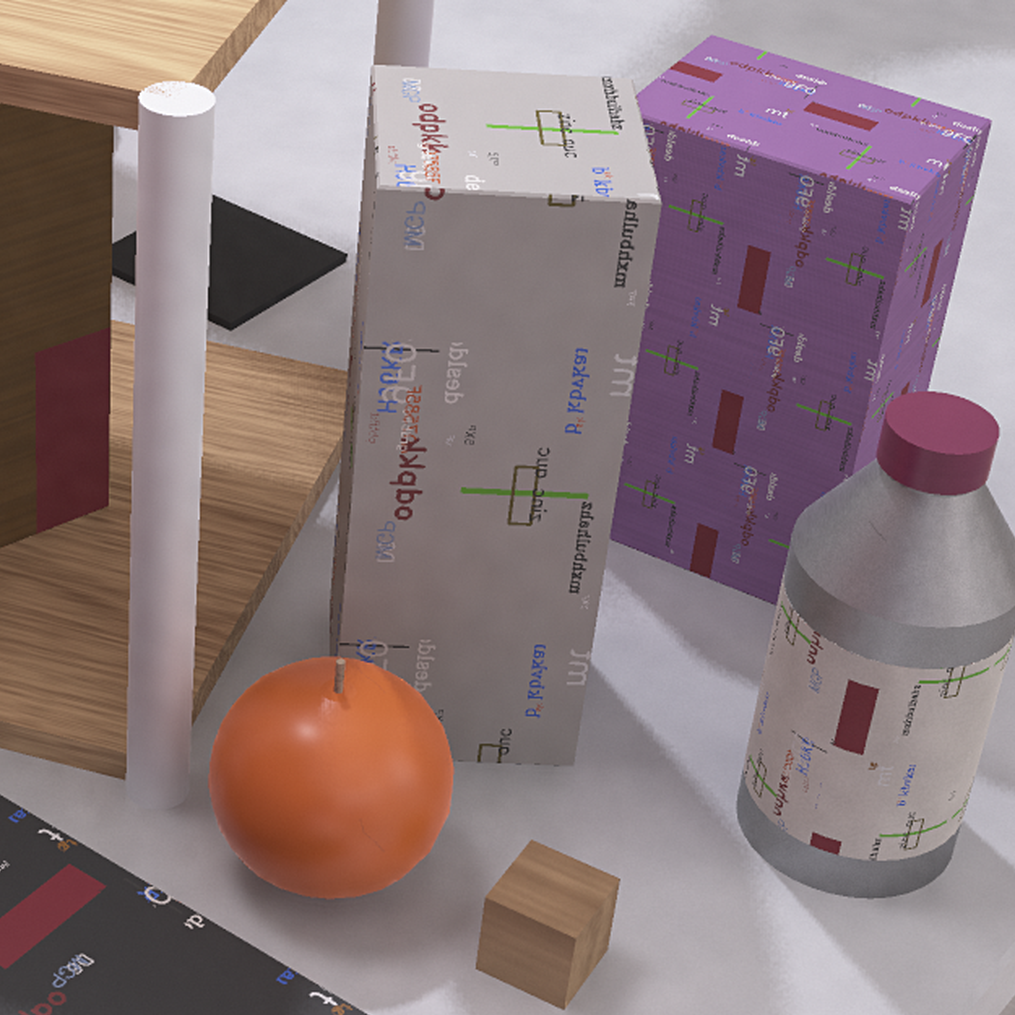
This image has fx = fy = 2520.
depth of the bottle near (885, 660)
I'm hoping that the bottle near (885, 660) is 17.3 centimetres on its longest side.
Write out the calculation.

Actual size: about 15.0 cm
Opposite edges: (821, 889), (954, 395)
Size in the image = sqrt((954 - 821)^2 + (889 - 395)^2) = 512 px
Distance from the camera = focal length * actual size / size in the image = 2520 * 15.0 / 512 = 73.8 cm
